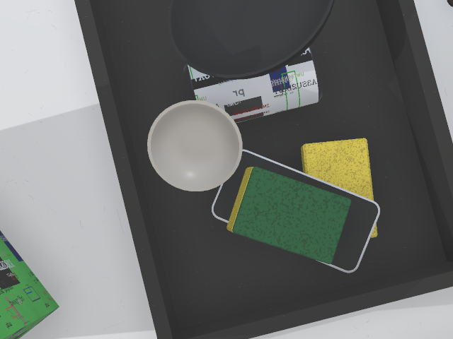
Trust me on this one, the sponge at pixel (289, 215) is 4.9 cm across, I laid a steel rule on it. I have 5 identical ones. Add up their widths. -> It works out to 24.5 cm.
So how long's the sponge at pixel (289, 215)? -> 7.8 cm end to end.
